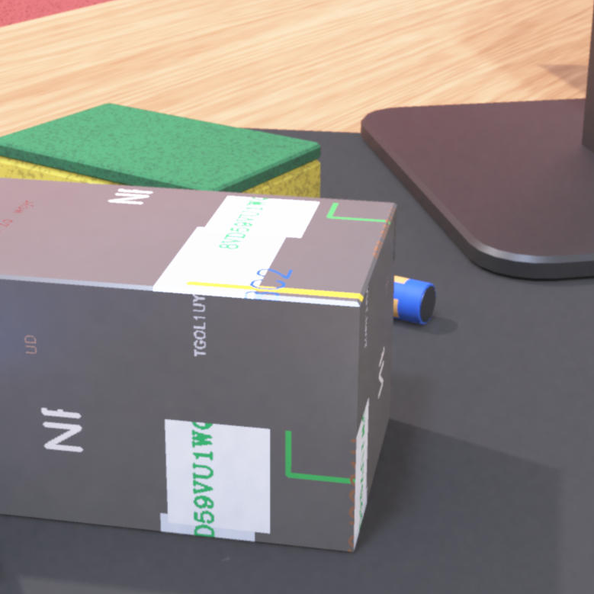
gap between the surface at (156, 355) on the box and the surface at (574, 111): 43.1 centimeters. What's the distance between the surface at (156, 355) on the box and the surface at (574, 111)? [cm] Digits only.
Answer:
43.1
